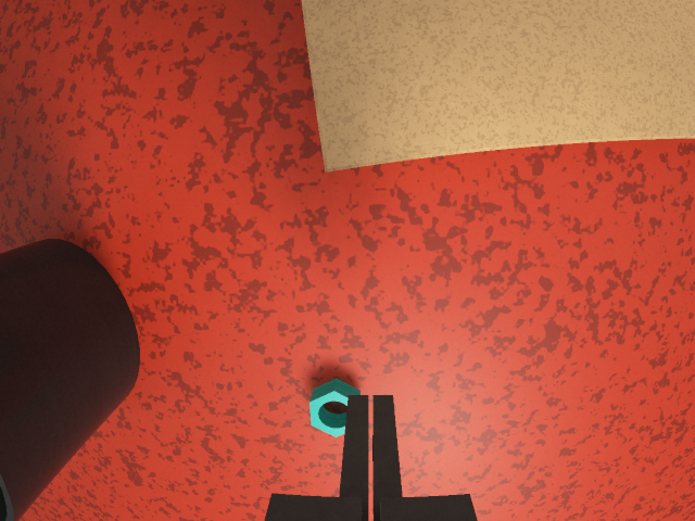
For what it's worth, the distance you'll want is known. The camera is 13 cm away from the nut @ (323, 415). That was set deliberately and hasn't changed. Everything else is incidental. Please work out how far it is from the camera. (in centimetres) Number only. 13
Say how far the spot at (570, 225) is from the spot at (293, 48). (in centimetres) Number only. 9.8
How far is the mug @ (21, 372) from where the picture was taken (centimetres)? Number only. 7.8
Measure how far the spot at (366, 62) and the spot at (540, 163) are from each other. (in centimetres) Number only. 6.6
